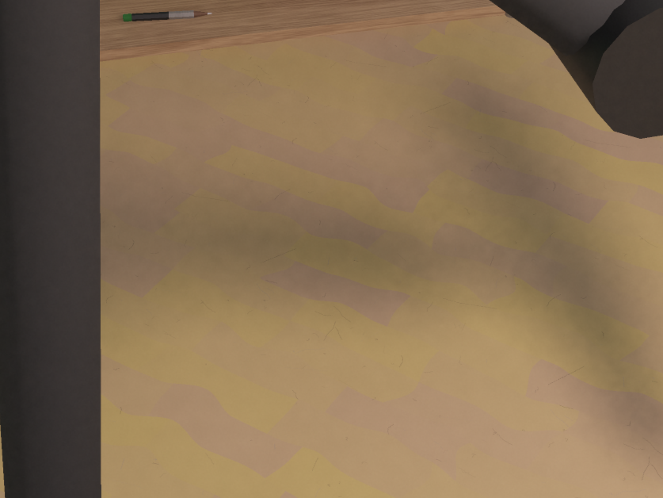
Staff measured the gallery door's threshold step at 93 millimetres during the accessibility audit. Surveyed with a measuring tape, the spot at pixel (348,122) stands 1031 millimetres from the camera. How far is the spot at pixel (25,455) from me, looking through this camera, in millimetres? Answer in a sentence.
It's 512 millimetres away.
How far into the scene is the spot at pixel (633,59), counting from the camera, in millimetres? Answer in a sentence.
The camera is 425 millimetres from the spot at pixel (633,59).
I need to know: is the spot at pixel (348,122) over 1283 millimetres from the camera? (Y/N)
N.
